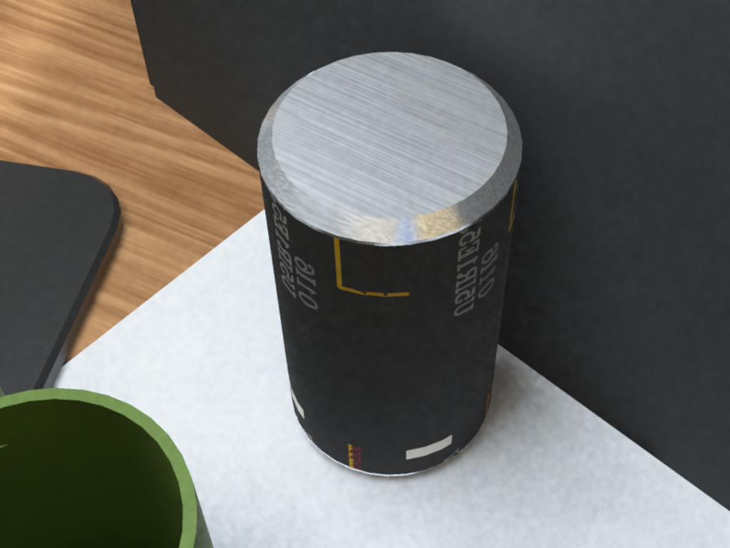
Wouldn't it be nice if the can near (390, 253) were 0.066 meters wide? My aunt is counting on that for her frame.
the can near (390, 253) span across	0.063 meters.
